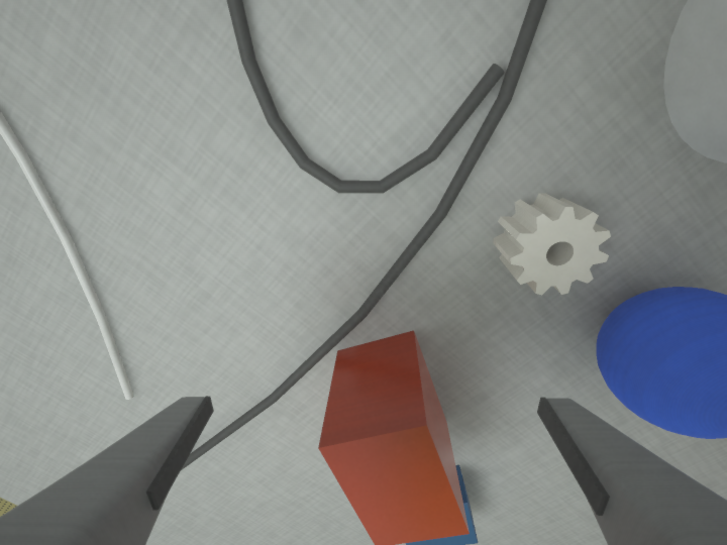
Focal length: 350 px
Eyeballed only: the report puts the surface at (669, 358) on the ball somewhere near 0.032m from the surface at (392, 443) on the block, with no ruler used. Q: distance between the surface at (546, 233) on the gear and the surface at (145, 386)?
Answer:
0.218m.
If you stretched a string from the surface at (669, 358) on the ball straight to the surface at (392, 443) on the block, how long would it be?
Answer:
0.099m.
